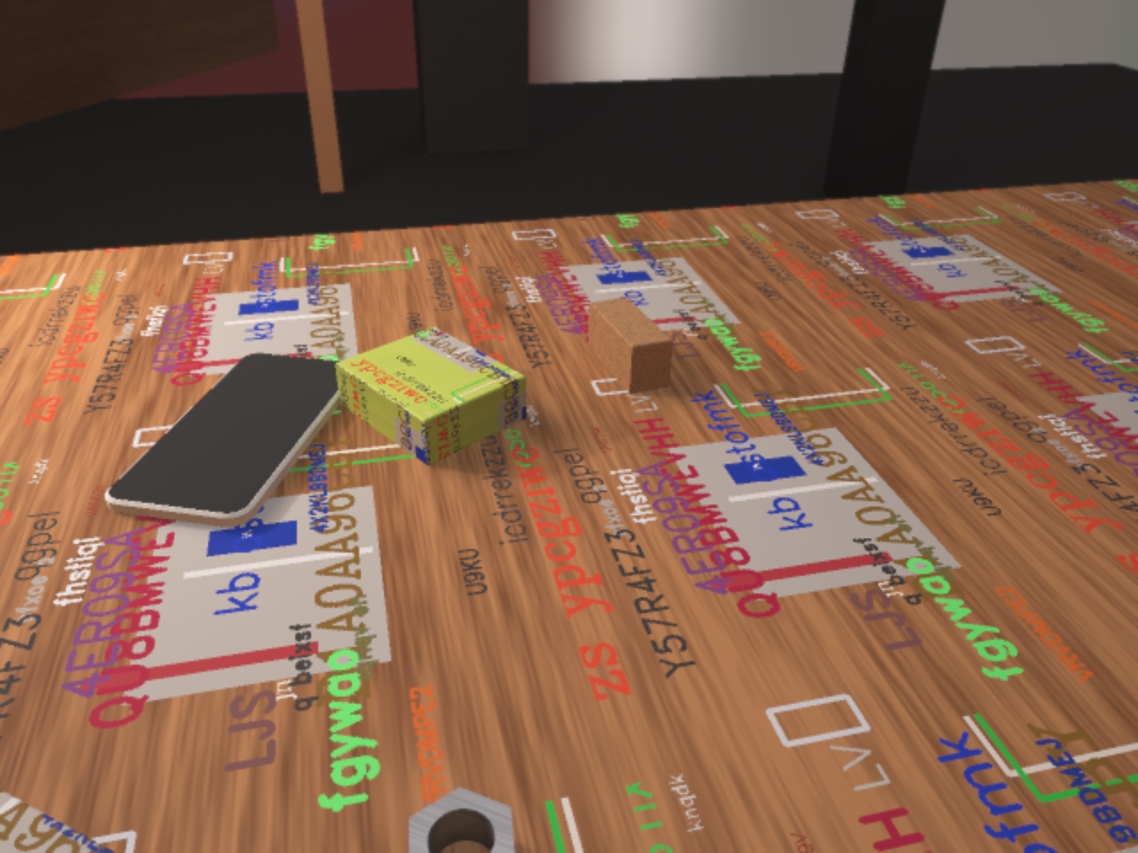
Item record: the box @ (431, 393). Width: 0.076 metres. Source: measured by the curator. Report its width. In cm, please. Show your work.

Actual span = 7.6 cm (as stated)
Answer: 7.6 cm
